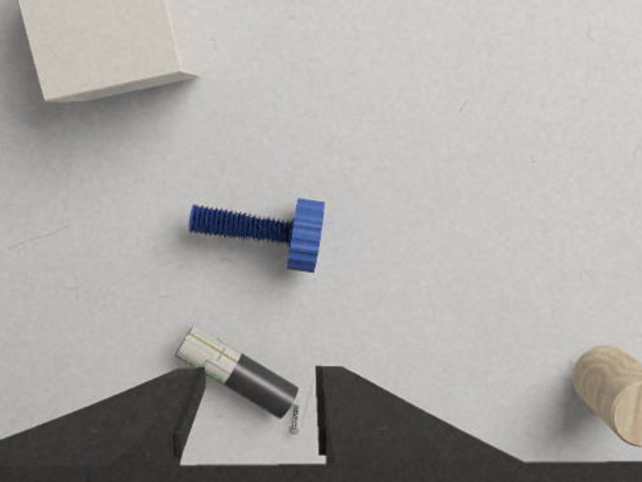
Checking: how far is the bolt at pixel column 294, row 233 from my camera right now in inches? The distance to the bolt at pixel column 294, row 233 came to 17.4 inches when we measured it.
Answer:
17.4 inches.
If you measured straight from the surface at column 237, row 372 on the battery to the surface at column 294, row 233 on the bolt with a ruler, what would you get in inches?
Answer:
4.4 inches.
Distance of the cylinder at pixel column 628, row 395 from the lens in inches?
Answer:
17.6 inches.
